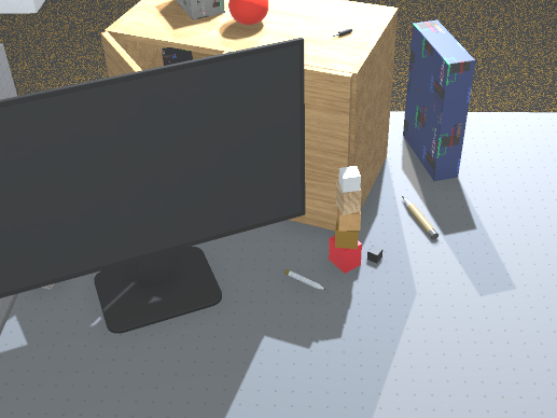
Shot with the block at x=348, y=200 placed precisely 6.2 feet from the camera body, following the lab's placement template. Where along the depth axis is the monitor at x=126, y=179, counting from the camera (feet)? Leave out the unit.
5.7
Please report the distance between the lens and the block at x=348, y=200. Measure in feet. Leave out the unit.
6.2
